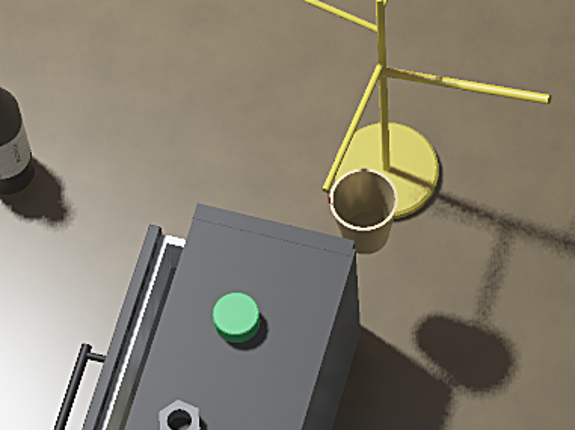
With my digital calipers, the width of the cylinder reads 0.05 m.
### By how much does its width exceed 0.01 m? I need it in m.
0.04 m

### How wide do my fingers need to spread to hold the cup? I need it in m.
0.07 m

